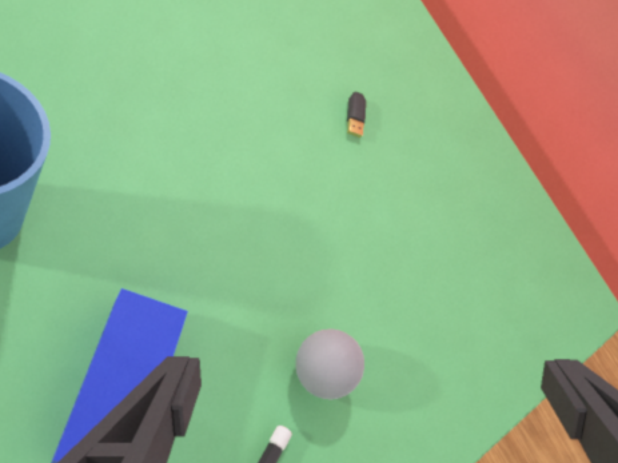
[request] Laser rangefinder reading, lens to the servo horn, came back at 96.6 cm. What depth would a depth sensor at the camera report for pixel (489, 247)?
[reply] 49.7 cm
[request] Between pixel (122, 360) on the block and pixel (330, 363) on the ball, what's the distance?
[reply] 11.6 cm
